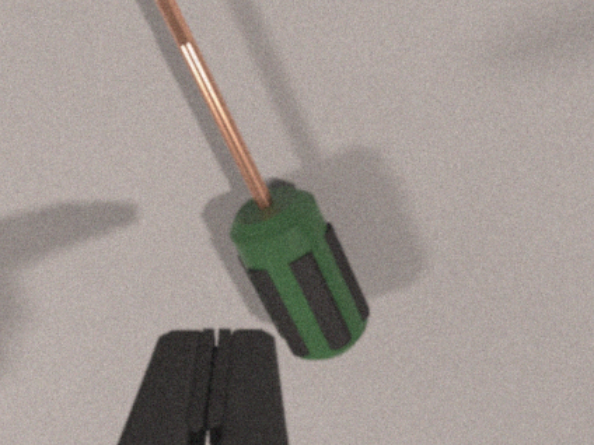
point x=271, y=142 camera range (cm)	14
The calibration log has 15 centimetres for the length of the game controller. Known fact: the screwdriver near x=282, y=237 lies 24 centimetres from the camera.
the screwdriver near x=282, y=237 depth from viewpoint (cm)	24
